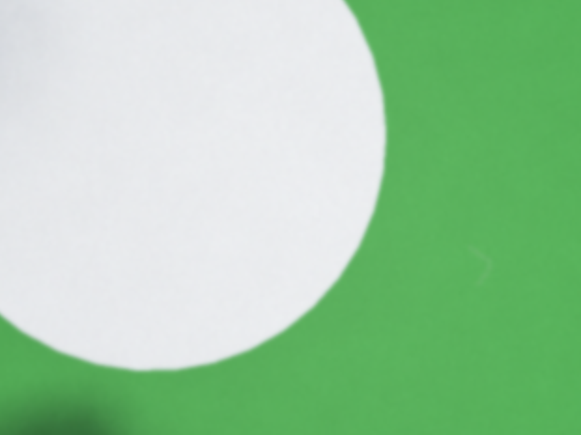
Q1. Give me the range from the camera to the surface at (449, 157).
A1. 0.16 metres.

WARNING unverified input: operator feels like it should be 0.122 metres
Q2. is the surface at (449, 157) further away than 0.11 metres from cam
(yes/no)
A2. Yes.

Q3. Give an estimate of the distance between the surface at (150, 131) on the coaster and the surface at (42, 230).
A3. 0.028 metres.

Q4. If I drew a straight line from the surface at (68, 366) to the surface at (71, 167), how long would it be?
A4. 0.04 metres.

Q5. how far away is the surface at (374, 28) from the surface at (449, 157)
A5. 0.031 metres.

